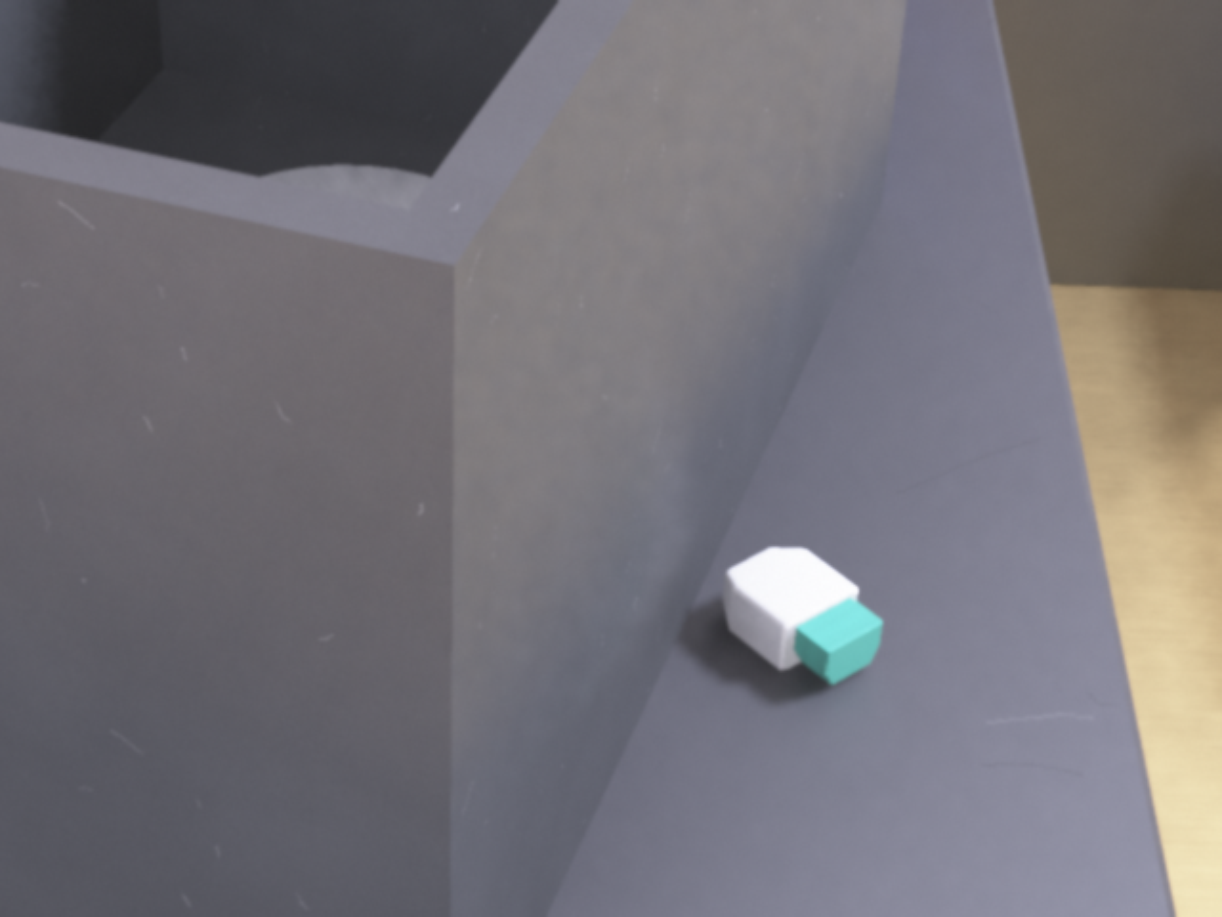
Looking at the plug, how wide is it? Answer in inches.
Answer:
0.9 inches
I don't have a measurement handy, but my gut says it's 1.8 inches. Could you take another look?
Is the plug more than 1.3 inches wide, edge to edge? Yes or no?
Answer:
no
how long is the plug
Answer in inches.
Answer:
1.2 inches
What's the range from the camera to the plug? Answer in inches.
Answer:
20.9 inches
